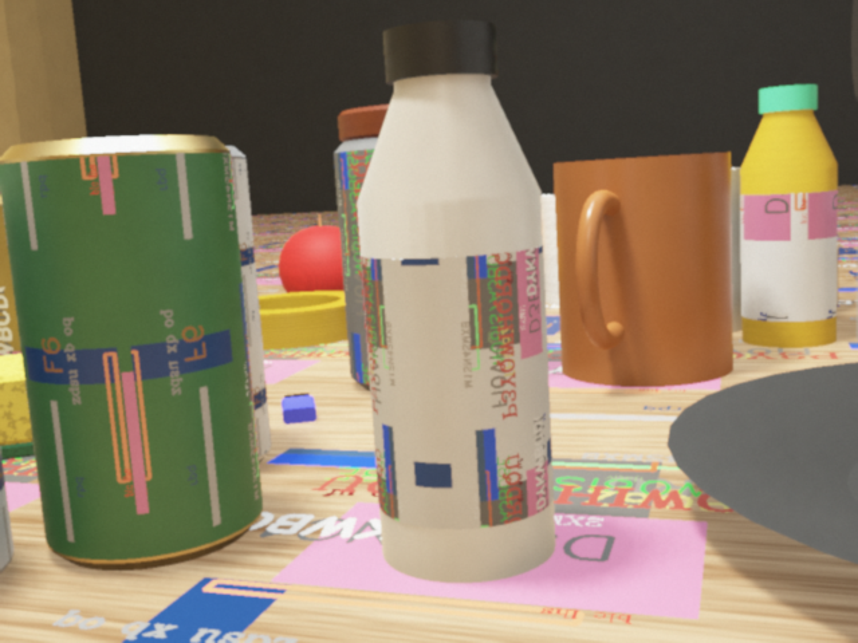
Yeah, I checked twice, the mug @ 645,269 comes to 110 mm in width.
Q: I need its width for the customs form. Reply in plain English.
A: Using the given value, 110 mm.
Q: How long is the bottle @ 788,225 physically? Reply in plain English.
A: 186 mm end to end.
